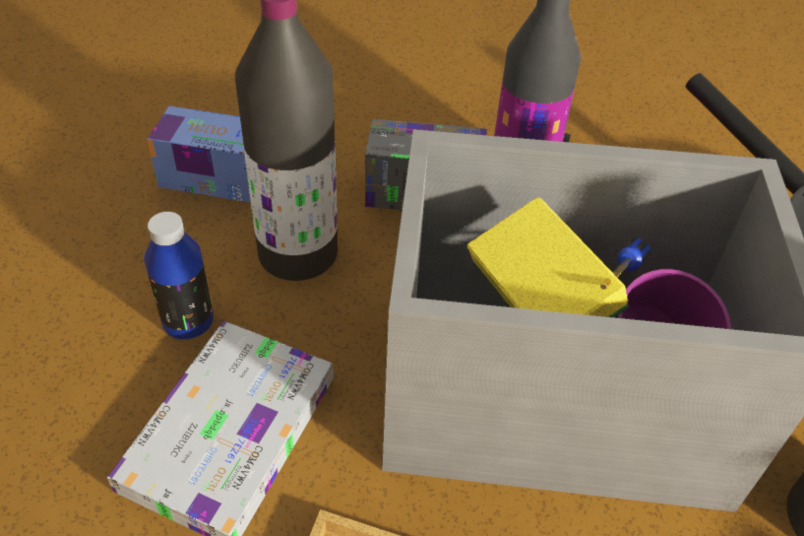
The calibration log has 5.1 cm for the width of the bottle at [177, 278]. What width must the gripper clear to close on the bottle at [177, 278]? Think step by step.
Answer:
Real span ≈ 5.1 cm (from the question)
So the width is 5.1 cm.
